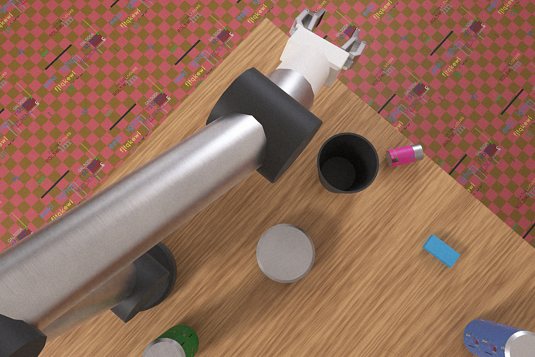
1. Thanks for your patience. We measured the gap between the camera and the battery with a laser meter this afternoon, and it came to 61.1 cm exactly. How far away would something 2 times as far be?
122.2 cm
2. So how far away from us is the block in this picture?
60.3 cm
